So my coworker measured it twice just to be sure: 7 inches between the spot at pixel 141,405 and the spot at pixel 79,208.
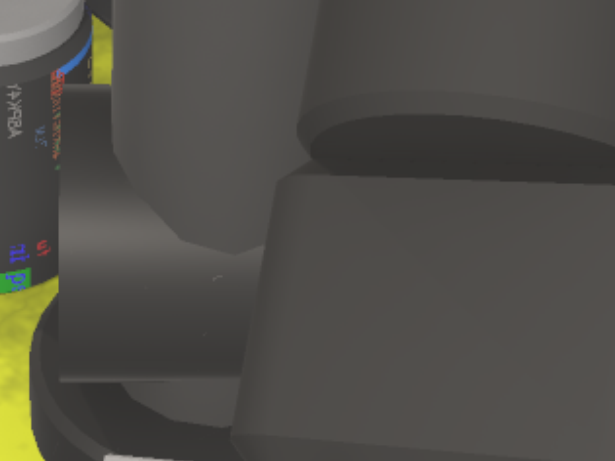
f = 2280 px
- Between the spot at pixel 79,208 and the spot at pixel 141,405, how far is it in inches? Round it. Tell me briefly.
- 7 inches
